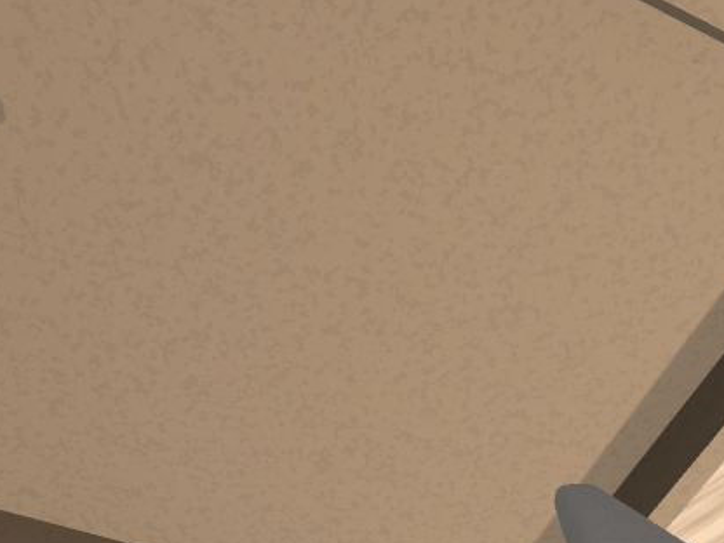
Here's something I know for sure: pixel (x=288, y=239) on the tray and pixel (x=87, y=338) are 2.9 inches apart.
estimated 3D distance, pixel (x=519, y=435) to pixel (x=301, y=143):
5.2 inches
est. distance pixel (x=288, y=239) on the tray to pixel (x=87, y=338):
2.9 inches
